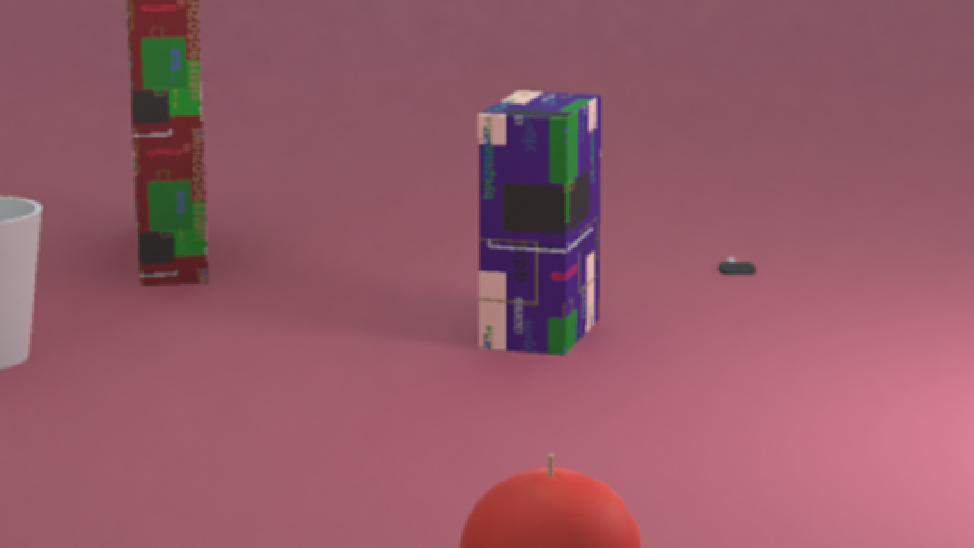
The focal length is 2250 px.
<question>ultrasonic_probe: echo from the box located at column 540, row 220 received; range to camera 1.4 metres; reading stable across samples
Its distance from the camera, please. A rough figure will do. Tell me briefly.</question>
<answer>The distance between the lens and the box located at column 540, row 220 is 1.4 metres.</answer>
